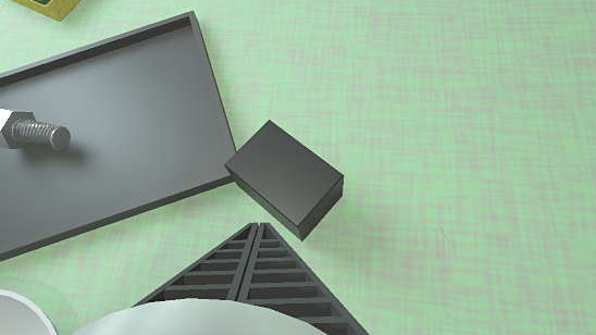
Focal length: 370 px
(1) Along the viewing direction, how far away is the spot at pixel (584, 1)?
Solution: About 32.6 cm.
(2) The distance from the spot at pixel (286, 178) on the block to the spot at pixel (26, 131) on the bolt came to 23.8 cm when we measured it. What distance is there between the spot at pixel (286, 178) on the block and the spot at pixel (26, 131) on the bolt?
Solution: 23.8 cm.
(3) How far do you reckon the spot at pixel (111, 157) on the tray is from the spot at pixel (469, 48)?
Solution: About 34 cm.
